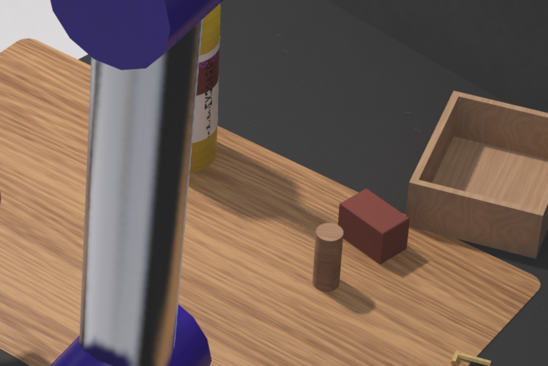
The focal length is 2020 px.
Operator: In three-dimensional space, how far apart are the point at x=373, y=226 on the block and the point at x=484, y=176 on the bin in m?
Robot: 0.19
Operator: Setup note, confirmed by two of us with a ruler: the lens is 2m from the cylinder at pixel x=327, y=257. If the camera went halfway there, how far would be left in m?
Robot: 1
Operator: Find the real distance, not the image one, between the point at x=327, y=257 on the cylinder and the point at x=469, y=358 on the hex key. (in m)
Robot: 0.17
